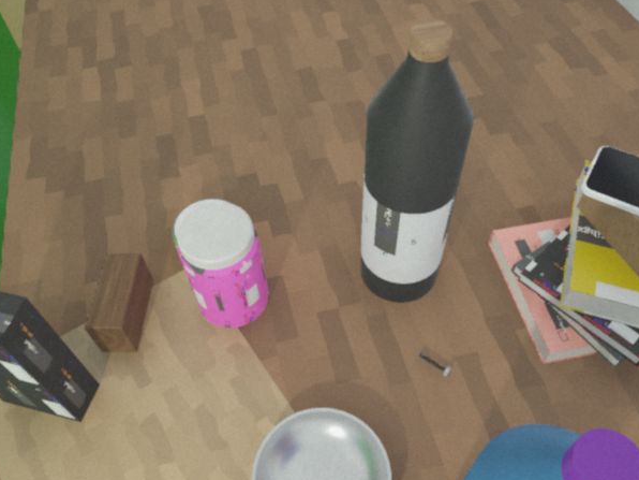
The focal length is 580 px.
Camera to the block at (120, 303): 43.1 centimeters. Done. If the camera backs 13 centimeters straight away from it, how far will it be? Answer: 56.1 centimeters
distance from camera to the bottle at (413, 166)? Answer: 34.5 centimeters
